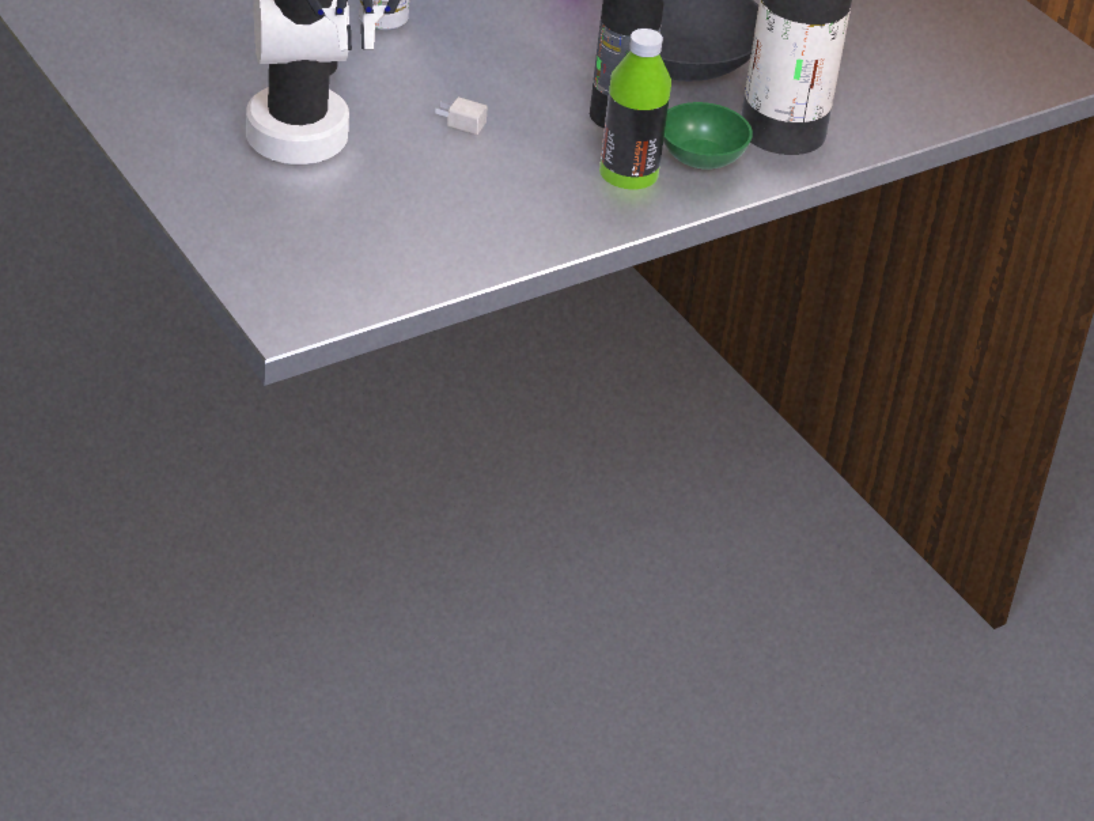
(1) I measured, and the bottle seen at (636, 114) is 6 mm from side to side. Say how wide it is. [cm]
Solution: 6 mm can't be right. It looks like about 6 centimetres.
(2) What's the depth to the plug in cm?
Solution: about 242 centimetres
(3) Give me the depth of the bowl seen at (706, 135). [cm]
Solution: about 244 centimetres
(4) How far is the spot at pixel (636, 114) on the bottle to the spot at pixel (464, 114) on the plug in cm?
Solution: about 19 centimetres
